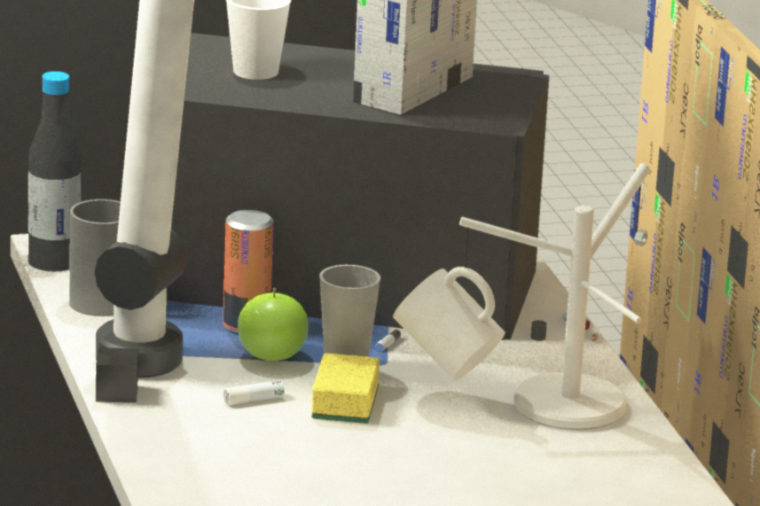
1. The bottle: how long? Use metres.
0.24 m, roughly.
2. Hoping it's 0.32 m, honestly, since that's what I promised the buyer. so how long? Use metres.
0.24 m.
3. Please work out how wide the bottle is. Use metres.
0.06 m or so.
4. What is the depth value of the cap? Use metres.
Looks like 4.03 m.
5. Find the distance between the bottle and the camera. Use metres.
4.1 m.
